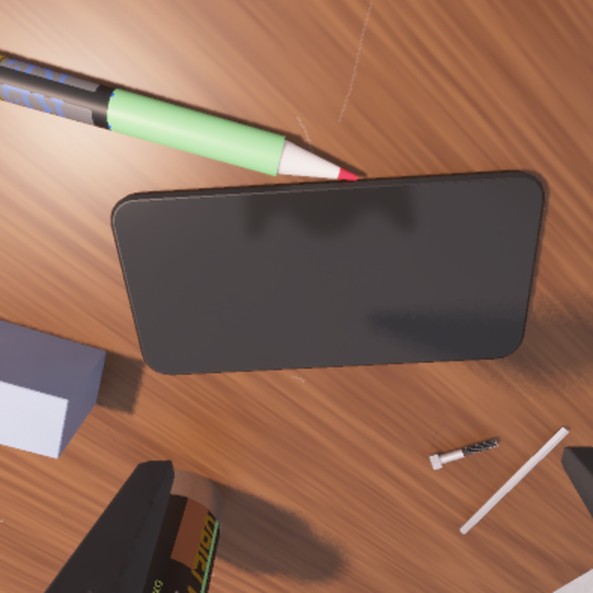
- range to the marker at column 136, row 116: 150mm
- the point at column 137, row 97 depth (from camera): 151mm
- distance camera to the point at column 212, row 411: 210mm
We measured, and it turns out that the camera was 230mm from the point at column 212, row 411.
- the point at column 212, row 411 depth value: 230mm
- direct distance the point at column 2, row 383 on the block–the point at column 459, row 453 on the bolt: 205mm
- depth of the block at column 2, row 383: 180mm
